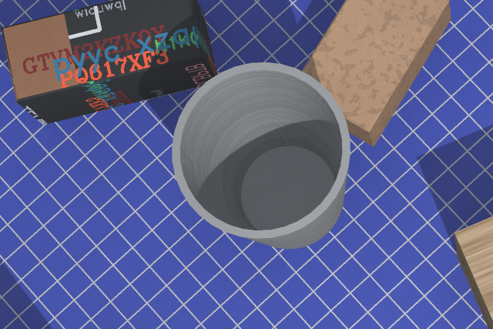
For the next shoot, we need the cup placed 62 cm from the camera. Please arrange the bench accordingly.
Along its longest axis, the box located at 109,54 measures 8 cm.
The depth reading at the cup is 79 cm.
